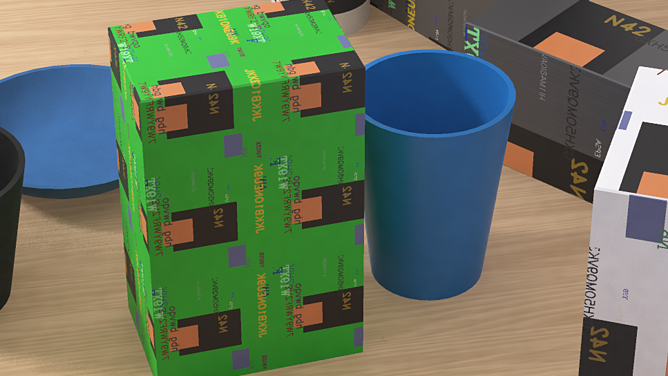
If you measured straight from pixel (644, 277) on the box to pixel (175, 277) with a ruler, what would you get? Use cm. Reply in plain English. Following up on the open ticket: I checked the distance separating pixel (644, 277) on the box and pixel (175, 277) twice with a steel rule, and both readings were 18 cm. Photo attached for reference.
It comes to 18 cm.
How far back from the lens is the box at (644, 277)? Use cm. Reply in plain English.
It's 58 cm away.
